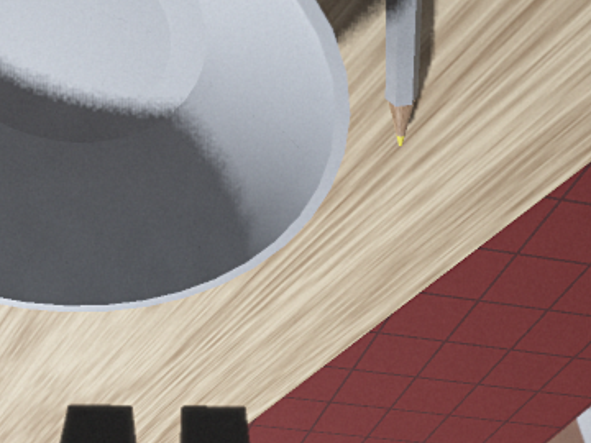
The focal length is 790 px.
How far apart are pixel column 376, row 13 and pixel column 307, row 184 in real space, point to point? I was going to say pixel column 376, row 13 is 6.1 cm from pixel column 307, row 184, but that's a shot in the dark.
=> The distance is about 4.7 cm.
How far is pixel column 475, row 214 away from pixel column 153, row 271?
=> Around 10.6 cm, point to point.
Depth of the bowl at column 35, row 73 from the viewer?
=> I'd say 19.5 cm.
